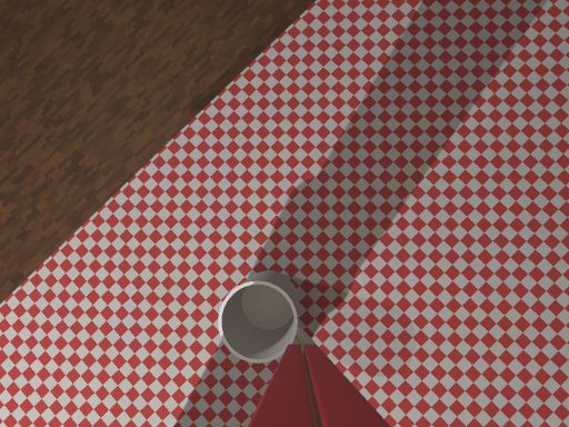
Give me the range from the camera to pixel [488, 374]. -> Pixel [488, 374] sits about 13.7 inches away.
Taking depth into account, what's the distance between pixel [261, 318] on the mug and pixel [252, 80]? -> About 11.4 inches apart.
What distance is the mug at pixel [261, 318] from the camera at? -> About 14.3 inches from the camera.
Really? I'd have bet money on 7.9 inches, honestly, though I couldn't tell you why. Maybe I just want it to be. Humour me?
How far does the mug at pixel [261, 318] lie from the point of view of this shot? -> It's roughly 14.3 inches from the lens.
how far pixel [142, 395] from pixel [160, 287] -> About 4.9 inches, straight-line.
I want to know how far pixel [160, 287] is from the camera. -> About 14.9 inches from the camera.
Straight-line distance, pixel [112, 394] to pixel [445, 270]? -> Somewhere around 16.2 inches.
